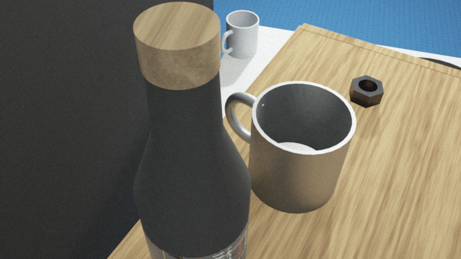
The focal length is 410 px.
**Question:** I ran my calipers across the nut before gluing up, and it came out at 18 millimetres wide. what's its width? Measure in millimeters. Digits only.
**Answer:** 18

